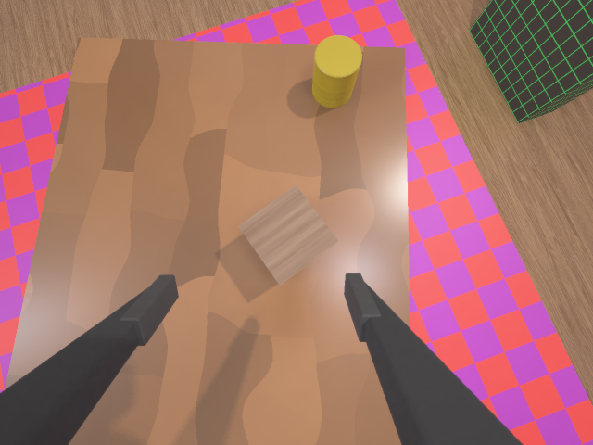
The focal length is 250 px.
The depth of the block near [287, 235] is 16.3 cm.
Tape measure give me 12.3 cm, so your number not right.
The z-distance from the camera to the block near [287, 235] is 12.3 cm.
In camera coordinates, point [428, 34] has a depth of 94 cm.
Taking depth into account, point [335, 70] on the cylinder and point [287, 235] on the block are 9.9 cm apart.
